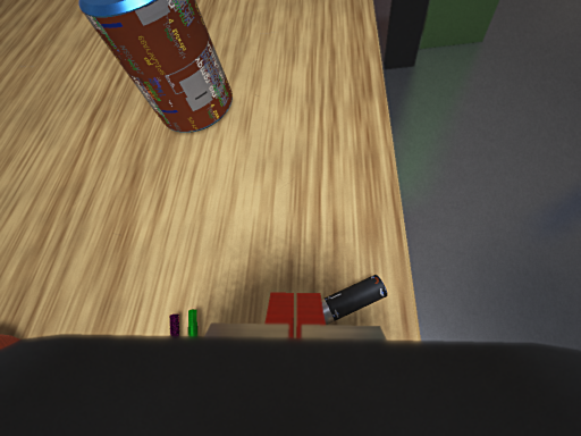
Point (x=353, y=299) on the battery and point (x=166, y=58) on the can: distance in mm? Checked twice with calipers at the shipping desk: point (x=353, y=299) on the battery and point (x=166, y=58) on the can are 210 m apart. That 210 m doesn't fit this picture. I'd estimate 209 mm.
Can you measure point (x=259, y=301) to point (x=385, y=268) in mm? The distance is about 84 mm.
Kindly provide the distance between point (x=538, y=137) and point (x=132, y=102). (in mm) Just about 1402 mm.
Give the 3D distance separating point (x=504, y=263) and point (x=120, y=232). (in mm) 1091 mm or so.
